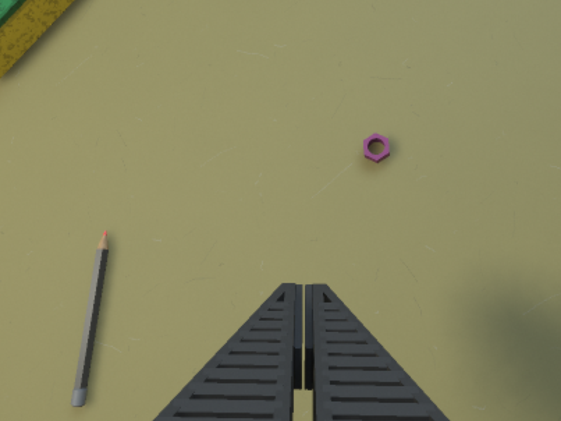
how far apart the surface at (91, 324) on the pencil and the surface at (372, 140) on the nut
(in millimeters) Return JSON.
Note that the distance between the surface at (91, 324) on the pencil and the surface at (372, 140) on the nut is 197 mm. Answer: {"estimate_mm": 197}
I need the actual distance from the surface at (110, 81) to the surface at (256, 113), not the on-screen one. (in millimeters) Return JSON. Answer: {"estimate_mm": 108}
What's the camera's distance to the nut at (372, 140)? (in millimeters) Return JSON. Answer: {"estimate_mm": 286}
